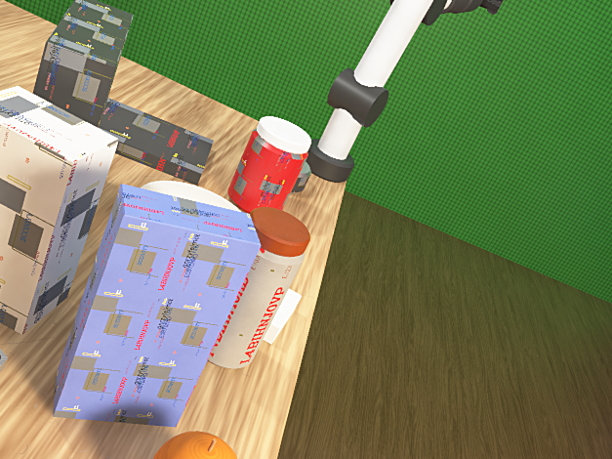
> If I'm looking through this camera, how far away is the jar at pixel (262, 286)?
approx. 56.8 centimeters
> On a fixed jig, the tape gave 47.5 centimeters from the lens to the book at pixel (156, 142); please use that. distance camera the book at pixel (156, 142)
47.5 centimeters
